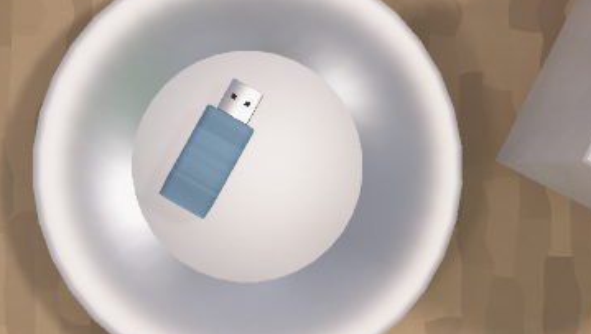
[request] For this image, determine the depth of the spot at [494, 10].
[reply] The spot at [494, 10] sits about 297 millimeters away.
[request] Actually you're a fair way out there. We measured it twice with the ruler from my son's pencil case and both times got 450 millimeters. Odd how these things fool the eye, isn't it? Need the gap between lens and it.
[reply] That's given as 450 millimeters.
